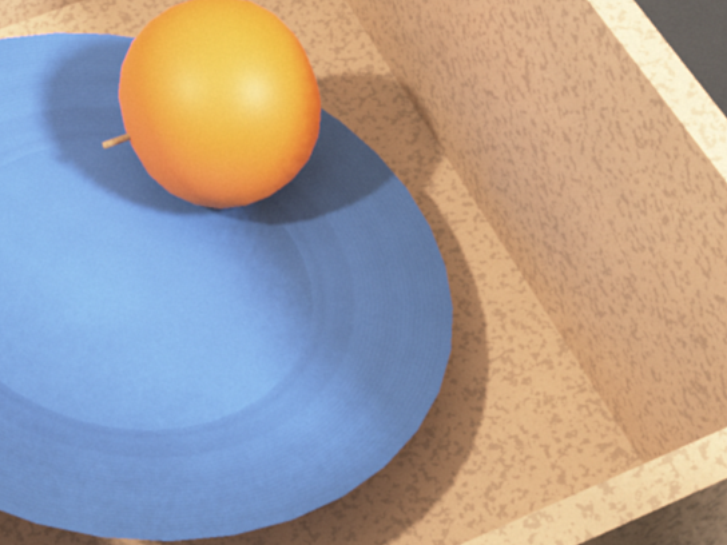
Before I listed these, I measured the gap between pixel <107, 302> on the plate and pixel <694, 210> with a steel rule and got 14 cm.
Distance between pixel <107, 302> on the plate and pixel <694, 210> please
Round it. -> 14 cm
